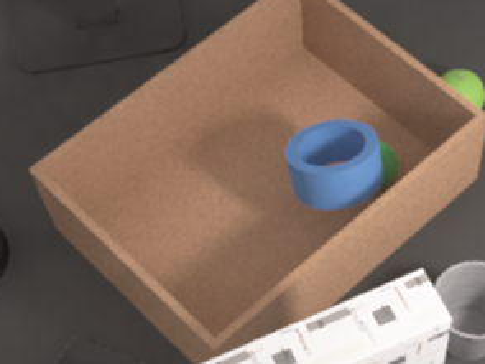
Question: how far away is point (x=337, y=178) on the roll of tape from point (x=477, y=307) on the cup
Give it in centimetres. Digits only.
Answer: 21.2

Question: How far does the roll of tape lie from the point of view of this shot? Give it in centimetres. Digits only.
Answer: 110.6

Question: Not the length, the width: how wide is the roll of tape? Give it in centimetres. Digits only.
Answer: 9.6

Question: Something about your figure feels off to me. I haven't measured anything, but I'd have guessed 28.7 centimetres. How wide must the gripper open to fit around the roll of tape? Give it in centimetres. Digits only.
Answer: 9.6

